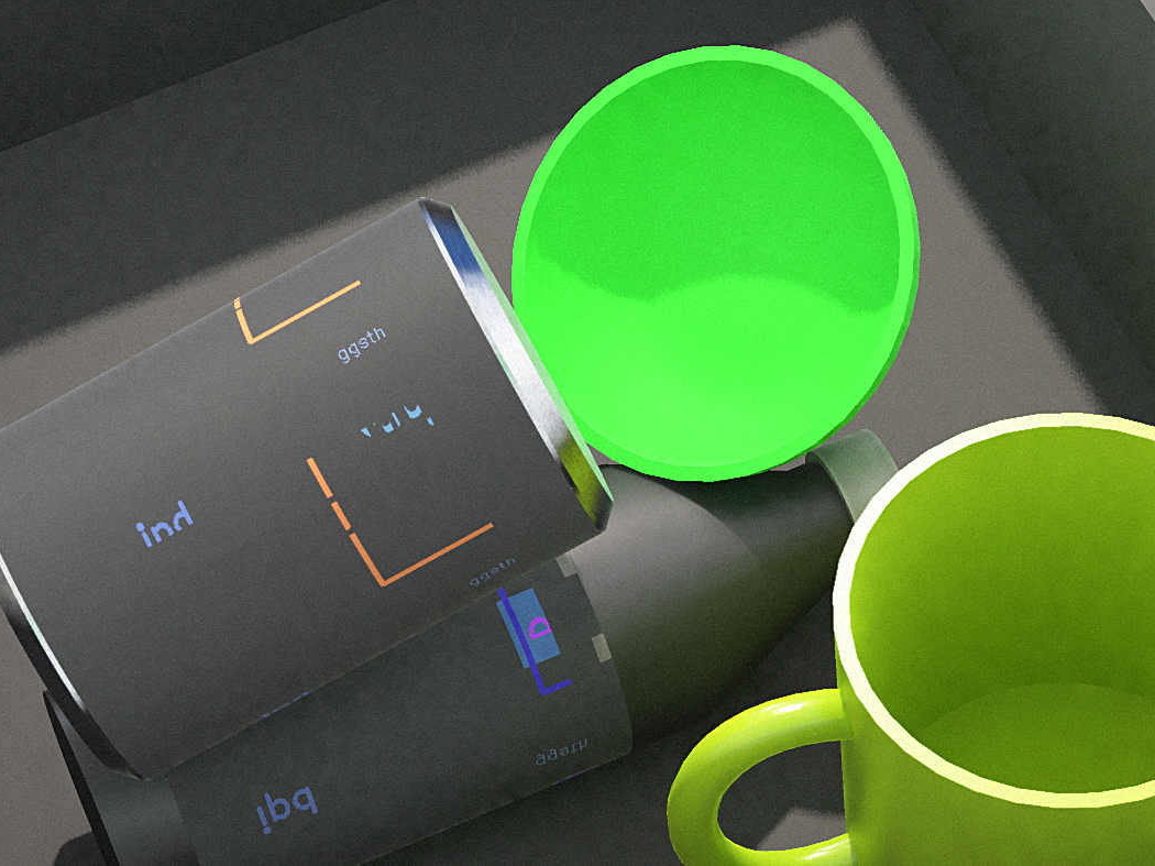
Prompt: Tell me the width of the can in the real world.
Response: 73 mm.

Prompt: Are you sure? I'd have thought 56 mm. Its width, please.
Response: 73 mm.

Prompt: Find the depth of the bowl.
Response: 986 mm.

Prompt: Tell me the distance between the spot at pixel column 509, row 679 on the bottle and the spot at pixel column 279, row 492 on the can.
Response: 92 mm.

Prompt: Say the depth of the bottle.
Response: 942 mm.

